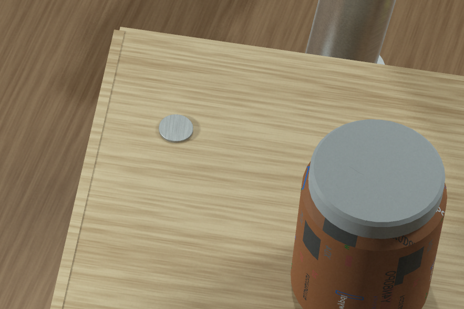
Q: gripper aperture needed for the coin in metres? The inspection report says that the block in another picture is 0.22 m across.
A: ~0.02 m
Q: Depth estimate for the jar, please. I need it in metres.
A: ~1.38 m
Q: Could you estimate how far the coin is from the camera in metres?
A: ~1.55 m
